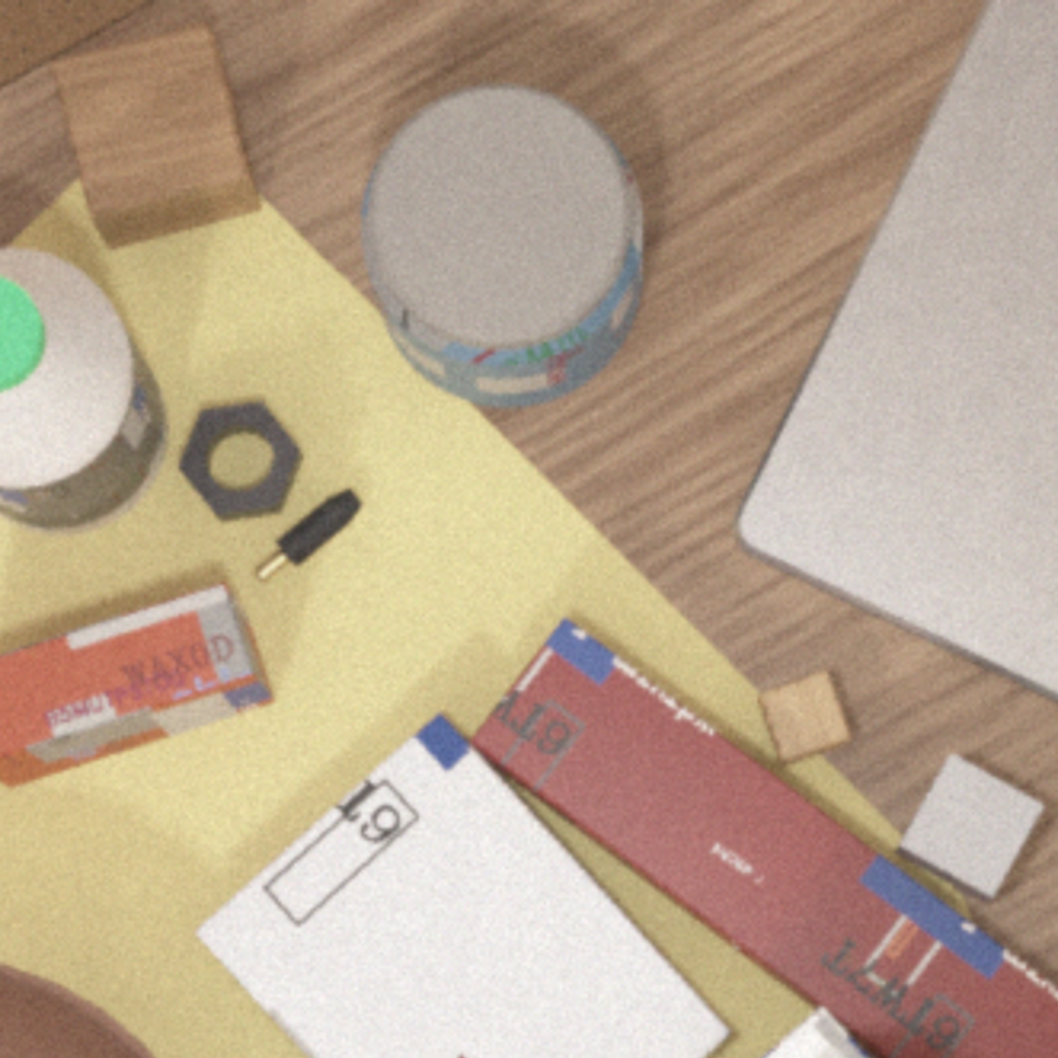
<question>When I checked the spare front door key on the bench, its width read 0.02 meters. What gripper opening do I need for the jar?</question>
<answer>Around 0.08 meters across.</answer>
